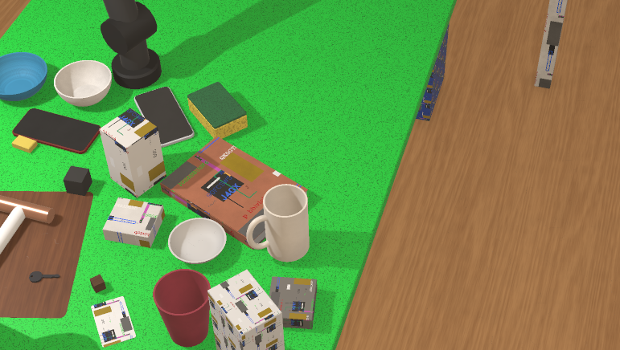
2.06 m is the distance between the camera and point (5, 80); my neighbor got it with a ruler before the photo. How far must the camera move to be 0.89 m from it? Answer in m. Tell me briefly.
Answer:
That comes to 1.17 m.
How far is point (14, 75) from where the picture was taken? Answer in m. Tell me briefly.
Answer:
The z-distance from the camera to point (14, 75) is 2.07 m.
